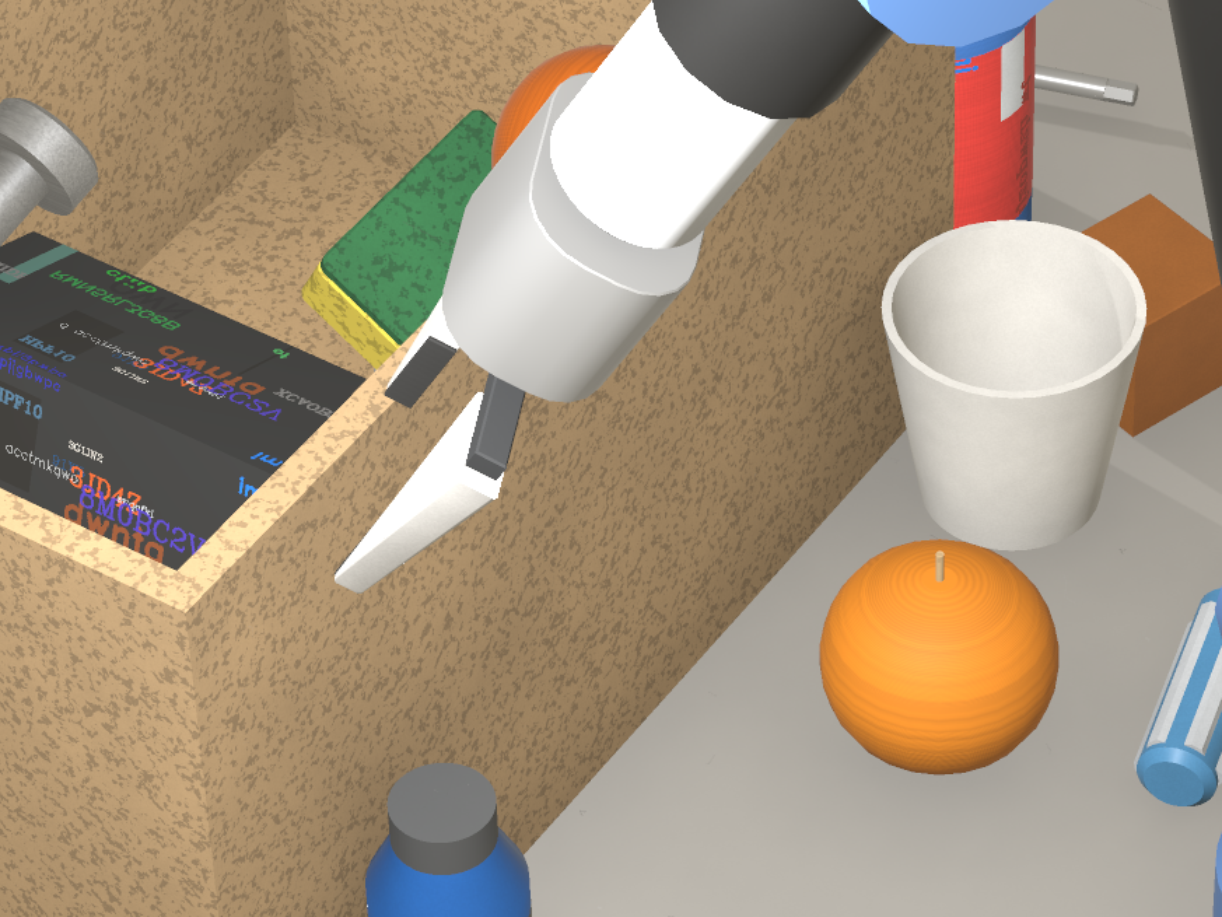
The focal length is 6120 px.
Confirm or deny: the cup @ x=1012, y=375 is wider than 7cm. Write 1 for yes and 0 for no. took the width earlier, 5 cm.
0

